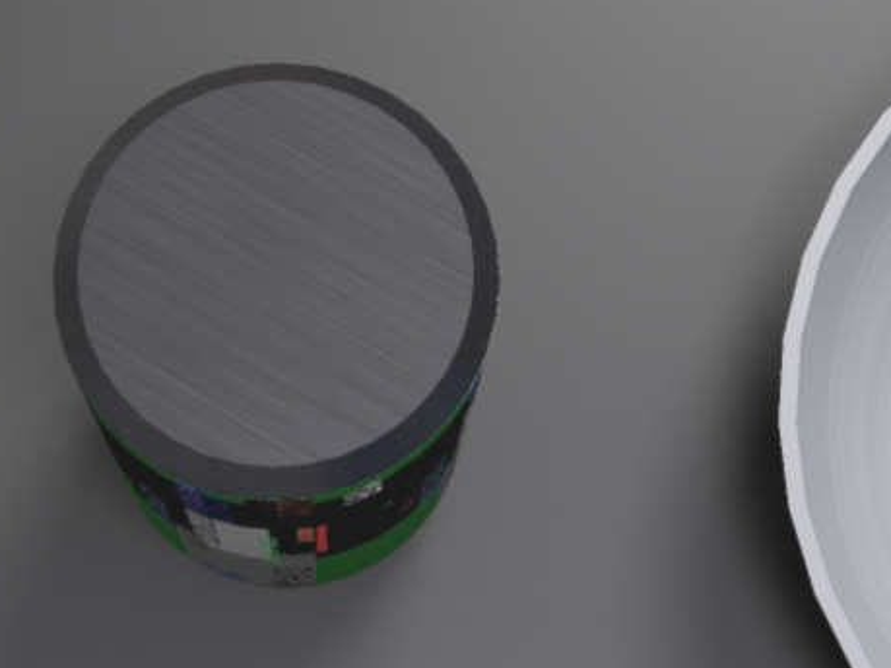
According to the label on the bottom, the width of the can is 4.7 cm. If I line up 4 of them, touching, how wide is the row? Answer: That would be 18.8 cm.
